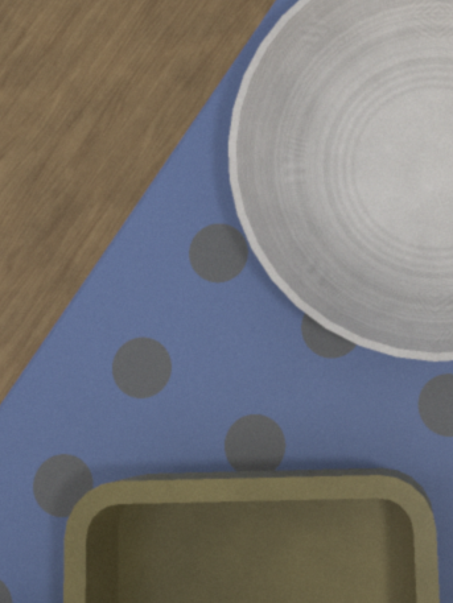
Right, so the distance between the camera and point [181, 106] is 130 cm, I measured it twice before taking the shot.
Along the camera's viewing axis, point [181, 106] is 130 cm out.
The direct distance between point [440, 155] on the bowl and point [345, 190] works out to 3.7 cm.
